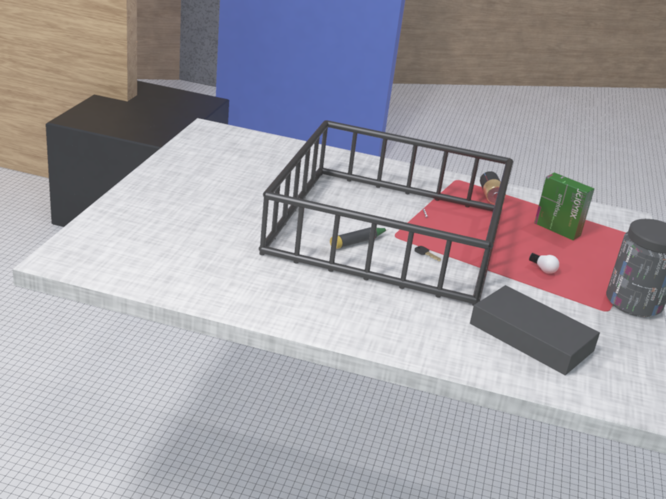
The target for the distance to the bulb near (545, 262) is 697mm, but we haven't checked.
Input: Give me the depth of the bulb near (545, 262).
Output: Around 1249mm
